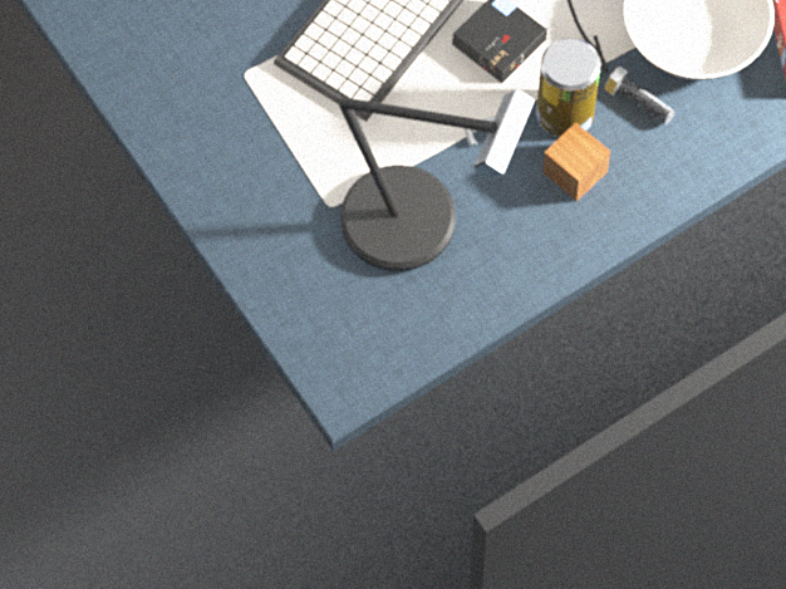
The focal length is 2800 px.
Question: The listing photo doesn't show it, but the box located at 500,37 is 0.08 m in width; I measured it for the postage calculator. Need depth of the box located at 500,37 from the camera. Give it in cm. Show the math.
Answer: Physical size = 8.0 cm (given)
Edges: (475, 11), (524, 60)
Size in the image = √((524 − 475)² + (60 − 11)²) = 69 px
Distance from the camera = focal length × physical size ÷ size in the image = 2800 × 8.0 ÷ 69 = 324.6 cm
